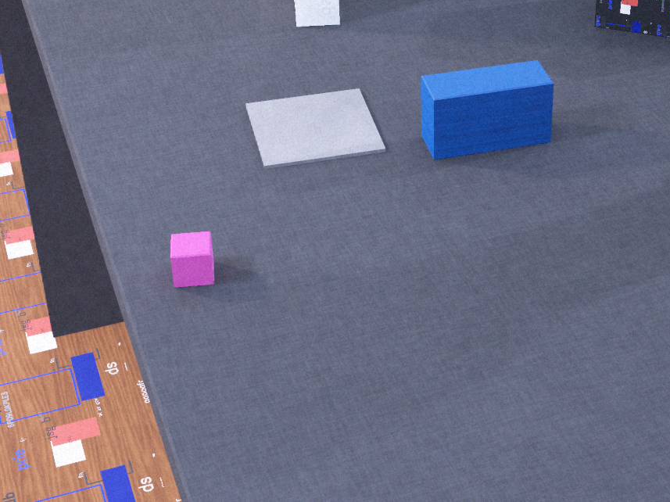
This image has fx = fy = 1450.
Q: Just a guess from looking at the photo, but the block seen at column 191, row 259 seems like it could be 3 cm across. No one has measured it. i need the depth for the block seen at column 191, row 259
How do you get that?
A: Real size ≈ 2.6 cm
Endpoints: (170, 261), (212, 257)
Size in pixels = √((212 - 170)² + (261 - 257)²) = 42 px
Depth = focal length · real size / size in pixels = 1450 · 2.6 / 42 = 89.8 cm
